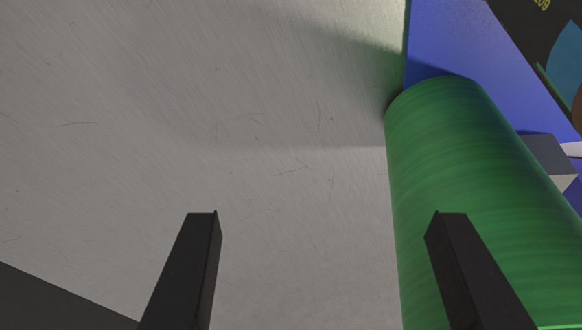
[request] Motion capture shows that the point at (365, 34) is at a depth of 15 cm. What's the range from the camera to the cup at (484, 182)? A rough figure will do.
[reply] 12 cm
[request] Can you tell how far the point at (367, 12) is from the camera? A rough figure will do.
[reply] 14 cm
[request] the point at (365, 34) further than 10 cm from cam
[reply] yes
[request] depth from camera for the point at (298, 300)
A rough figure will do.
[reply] 38 cm
